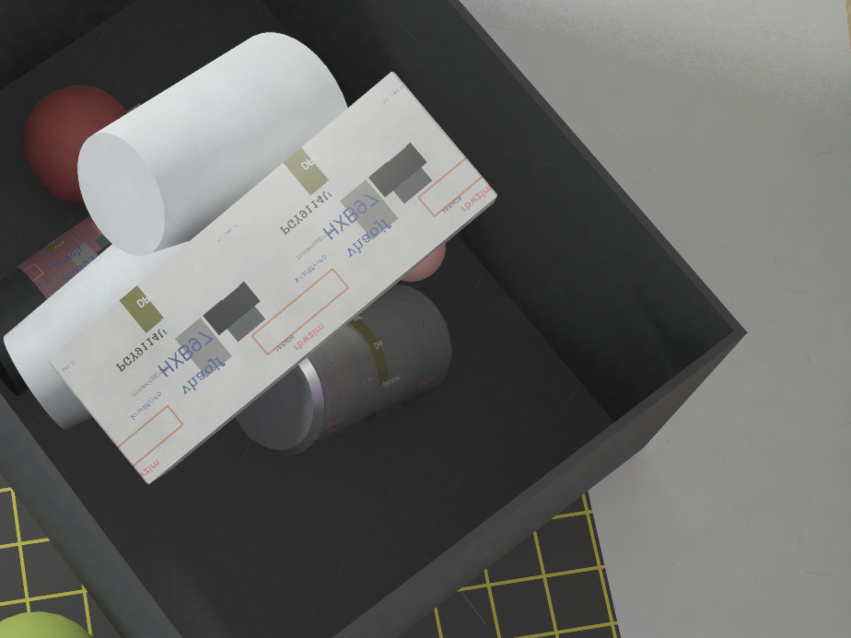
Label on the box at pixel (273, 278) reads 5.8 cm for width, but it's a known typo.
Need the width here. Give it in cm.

7.4 cm.

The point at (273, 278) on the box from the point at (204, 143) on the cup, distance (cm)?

7.2 cm.

